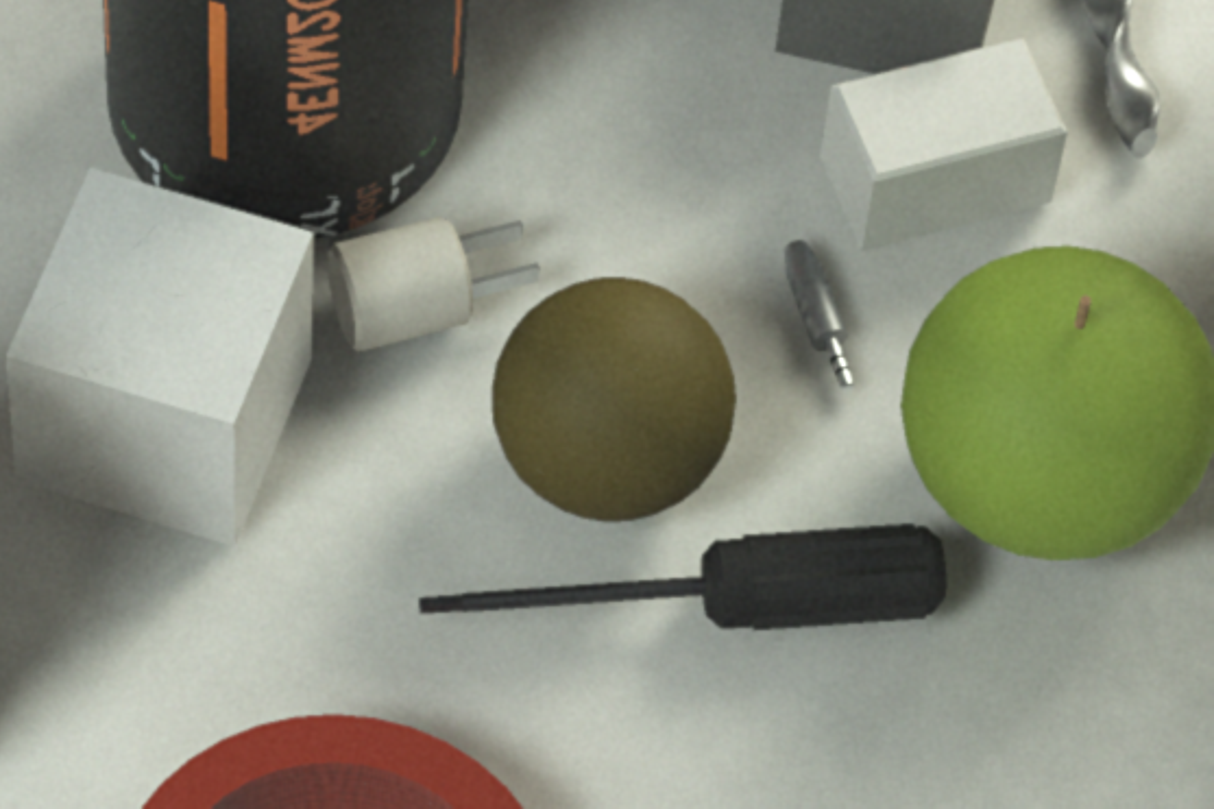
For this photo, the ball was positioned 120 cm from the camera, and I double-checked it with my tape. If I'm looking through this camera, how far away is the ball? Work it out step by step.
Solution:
Depth = 120.0 cm (from the question)
Answer: 120.0 cm
